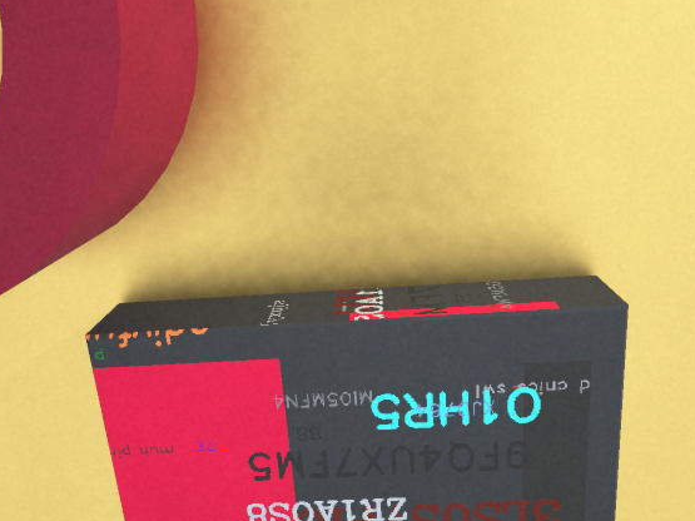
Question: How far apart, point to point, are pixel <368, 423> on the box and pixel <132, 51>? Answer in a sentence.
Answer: The straight-line distance between pixel <368, 423> on the box and pixel <132, 51> is 4 inches.

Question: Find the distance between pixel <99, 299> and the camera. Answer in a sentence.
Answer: Seen from the camera, pixel <99, 299> lies at a depth of 7 inches.

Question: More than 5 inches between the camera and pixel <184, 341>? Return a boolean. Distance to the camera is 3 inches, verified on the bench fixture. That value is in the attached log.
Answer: False

